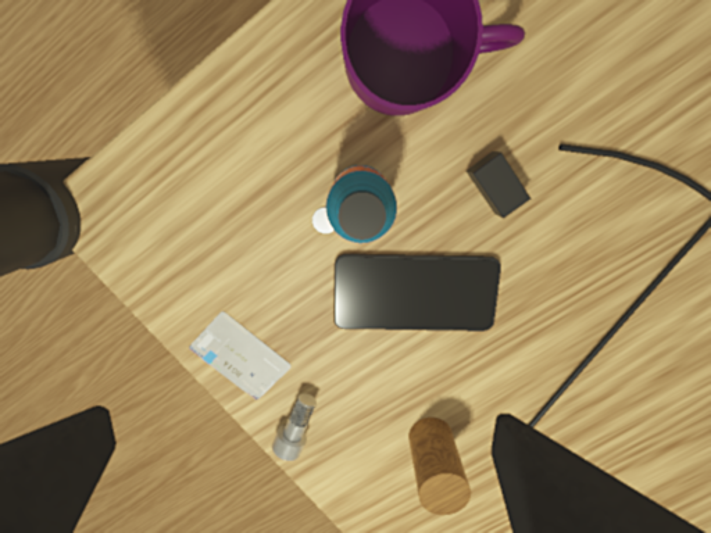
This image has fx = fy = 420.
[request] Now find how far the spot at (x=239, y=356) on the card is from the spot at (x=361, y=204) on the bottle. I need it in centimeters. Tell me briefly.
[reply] It's about 22.5cm.
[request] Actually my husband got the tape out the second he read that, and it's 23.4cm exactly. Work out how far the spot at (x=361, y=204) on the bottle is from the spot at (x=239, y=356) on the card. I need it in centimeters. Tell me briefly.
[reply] 23.4cm, as you mentioned.
